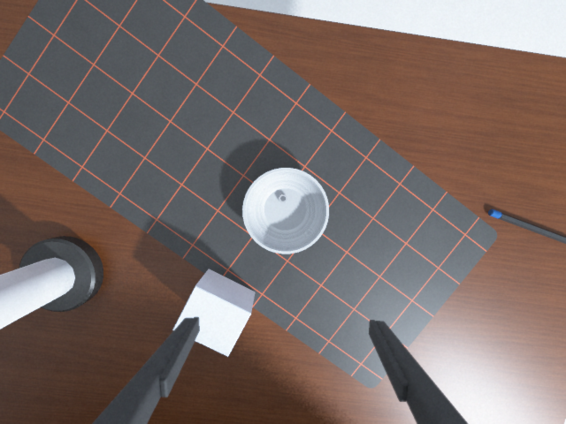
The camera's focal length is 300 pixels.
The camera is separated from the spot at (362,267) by 0.379 metres.
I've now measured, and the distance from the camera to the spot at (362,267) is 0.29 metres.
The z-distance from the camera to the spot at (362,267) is 0.29 metres.
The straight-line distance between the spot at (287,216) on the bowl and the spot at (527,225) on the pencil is 0.229 metres.
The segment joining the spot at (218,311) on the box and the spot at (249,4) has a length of 0.783 metres.
